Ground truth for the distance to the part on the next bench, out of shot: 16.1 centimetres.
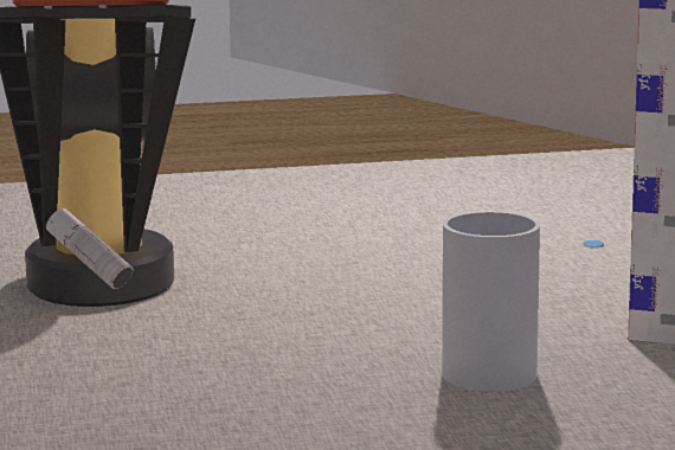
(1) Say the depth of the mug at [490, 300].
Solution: 124.2 centimetres.
